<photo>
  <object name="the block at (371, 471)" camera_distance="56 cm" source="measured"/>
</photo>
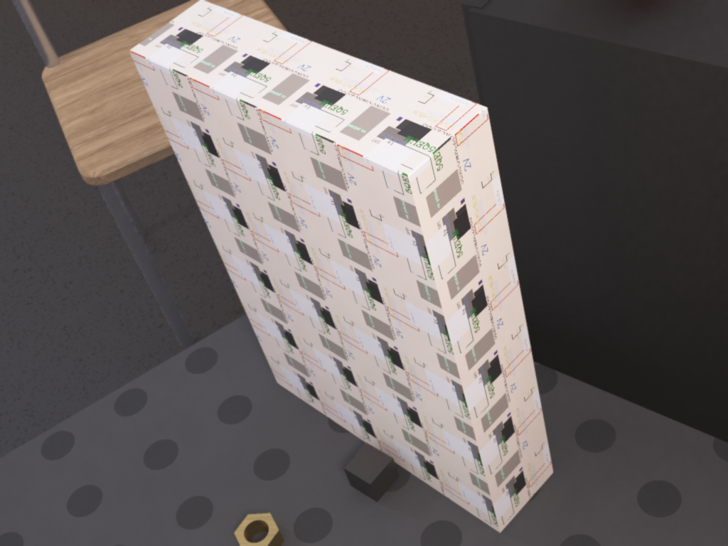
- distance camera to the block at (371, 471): 56 cm
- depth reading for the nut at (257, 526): 56.8 cm
